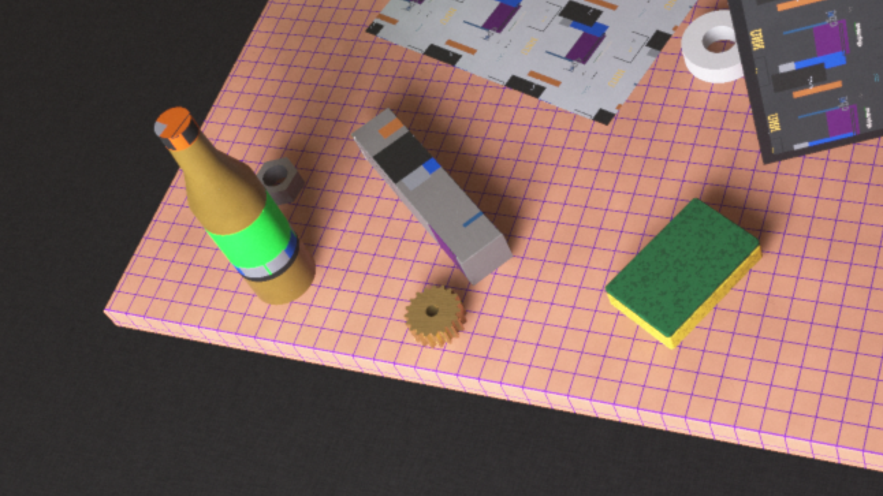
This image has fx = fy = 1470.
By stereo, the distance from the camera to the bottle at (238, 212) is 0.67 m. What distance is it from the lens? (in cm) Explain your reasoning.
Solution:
Distance = 67.0 cm (as stated)
No estimate is needed, so the answer is 67.0 cm.
